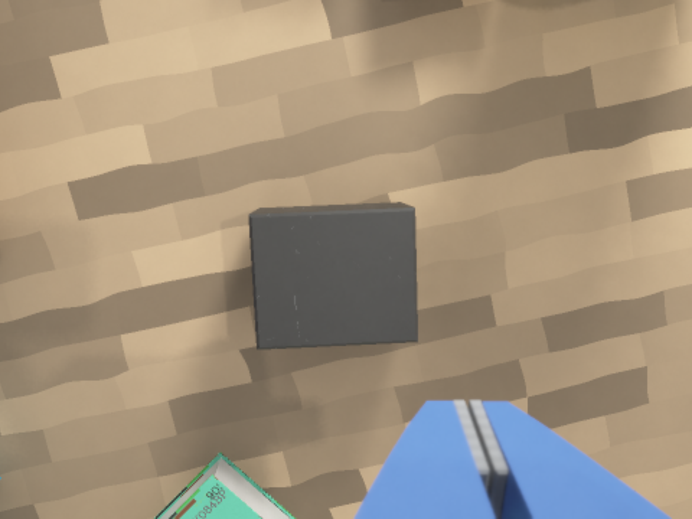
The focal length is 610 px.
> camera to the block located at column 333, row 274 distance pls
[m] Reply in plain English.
Close to 0.227 metres.
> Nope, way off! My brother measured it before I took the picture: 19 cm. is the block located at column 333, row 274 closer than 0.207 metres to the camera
Yes
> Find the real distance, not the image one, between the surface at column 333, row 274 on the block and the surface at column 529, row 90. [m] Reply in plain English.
It comes to 0.1 metres.
